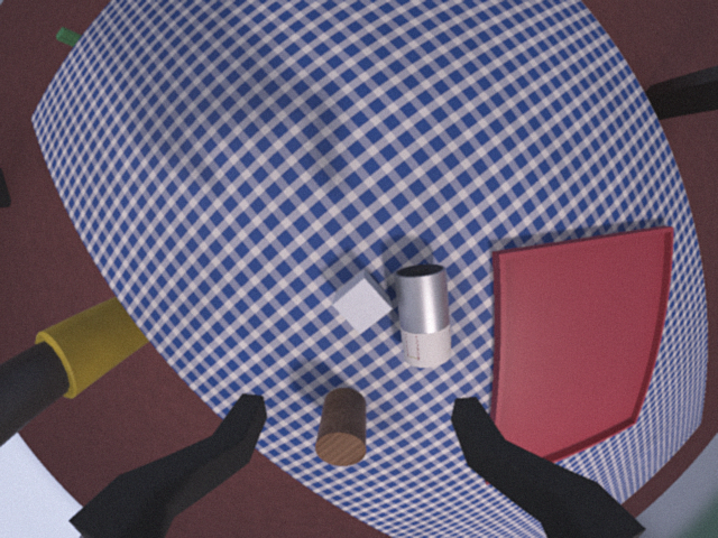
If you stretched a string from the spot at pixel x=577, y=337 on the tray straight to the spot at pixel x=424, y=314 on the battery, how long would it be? Measured in 3D, the distance from the spot at pixel x=577, y=337 on the tray to the spot at pixel x=424, y=314 on the battery is 6.2 inches.
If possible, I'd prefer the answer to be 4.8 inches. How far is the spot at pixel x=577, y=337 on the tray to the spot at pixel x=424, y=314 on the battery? Going straight from the spot at pixel x=577, y=337 on the tray to the spot at pixel x=424, y=314 on the battery covers 6.2 inches.
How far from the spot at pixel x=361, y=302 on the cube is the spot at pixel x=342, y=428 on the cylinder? The Euclidean distance from the spot at pixel x=342, y=428 on the cylinder to the spot at pixel x=361, y=302 on the cube measures 3.3 inches.
